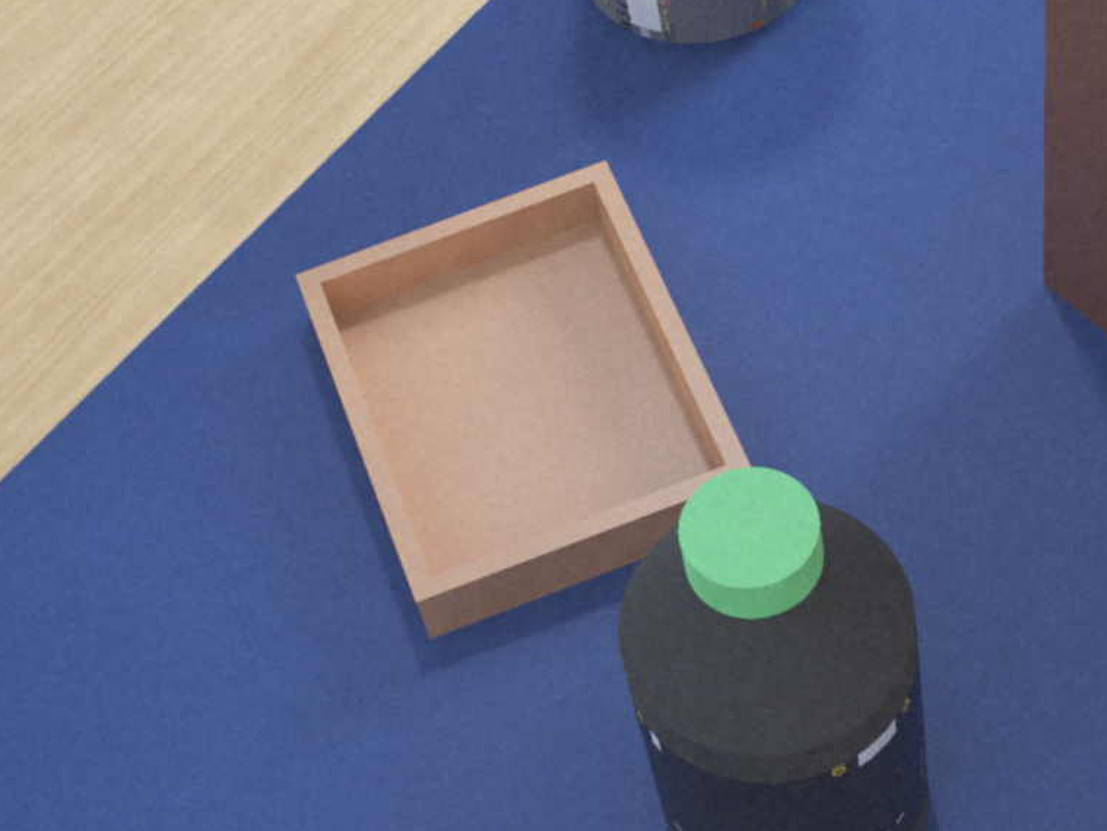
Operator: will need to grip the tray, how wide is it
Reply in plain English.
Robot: 96 mm or so.
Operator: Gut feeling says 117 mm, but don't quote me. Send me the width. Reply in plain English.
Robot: 96 mm
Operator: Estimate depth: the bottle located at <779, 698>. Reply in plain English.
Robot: Estimated at 568 mm.
